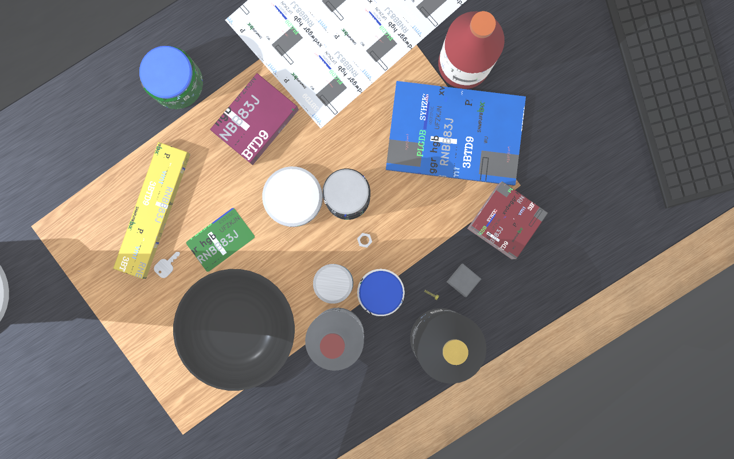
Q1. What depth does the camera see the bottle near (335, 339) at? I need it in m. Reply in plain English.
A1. 1.56 m, roughly.

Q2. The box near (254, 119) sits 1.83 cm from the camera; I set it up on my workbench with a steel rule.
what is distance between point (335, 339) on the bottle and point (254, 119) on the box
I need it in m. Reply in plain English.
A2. That's roughly 0.41 m.

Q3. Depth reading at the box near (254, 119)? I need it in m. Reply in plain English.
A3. Roughly 1.83 m. The 1.83 cm figure must have the wrong number or unit.

